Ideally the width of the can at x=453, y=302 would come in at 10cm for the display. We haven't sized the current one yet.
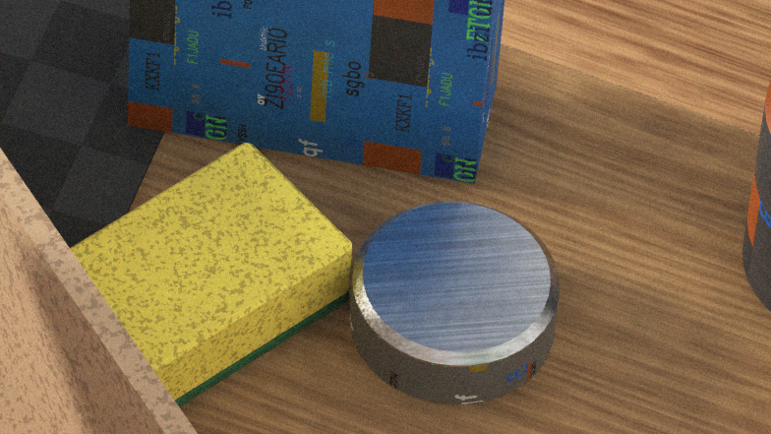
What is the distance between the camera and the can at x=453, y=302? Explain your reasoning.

Physical size ≈ 8.4 cm
Opposite edges: (351, 291), (555, 315)
Apparent size = √((555 - 351)² + (315 - 291)²) = 205 px
Focal length ≈ 5690 px
Distance from the camera = focal length · physical size / apparent size = 5690 · 8.4 / 205 = 233.2 cm
